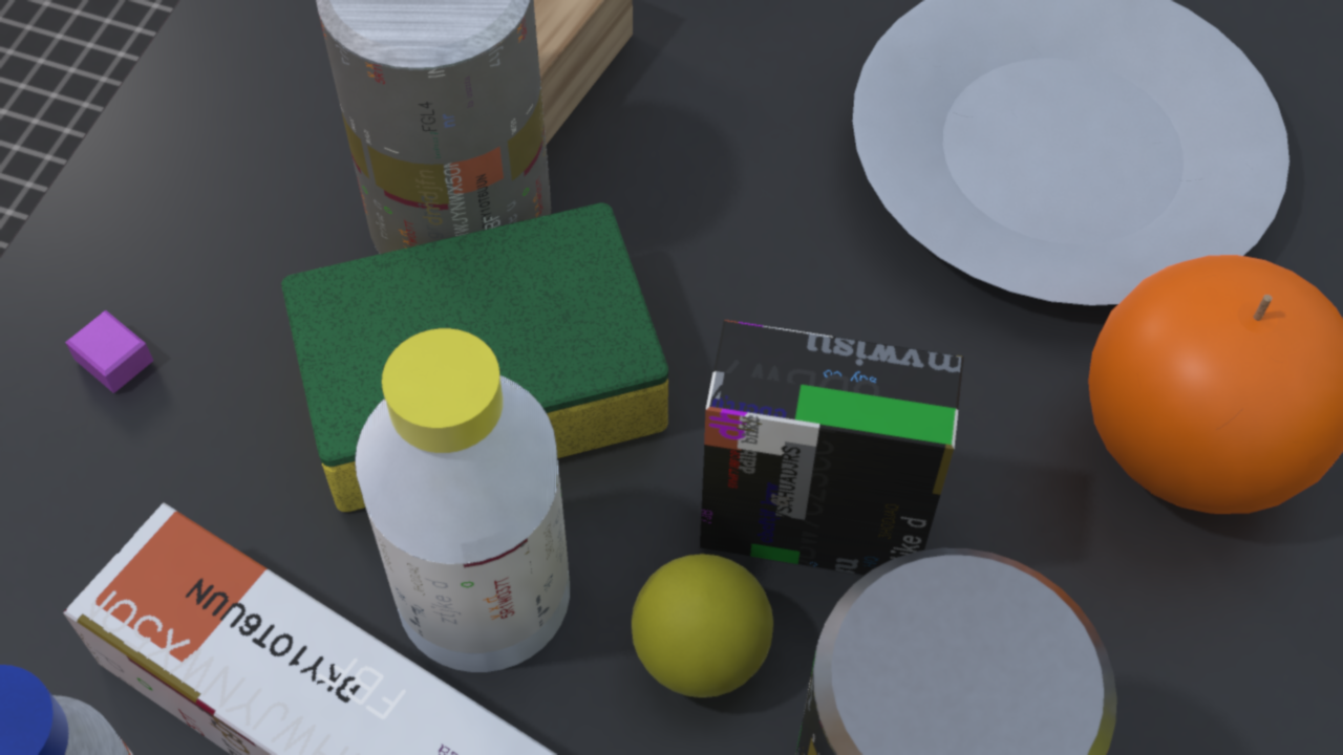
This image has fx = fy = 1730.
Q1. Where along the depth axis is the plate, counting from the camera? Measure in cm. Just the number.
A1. 64.7

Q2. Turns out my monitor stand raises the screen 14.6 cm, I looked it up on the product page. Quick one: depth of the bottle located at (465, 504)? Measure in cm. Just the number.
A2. 45.6

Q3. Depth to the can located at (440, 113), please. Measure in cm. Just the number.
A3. 53

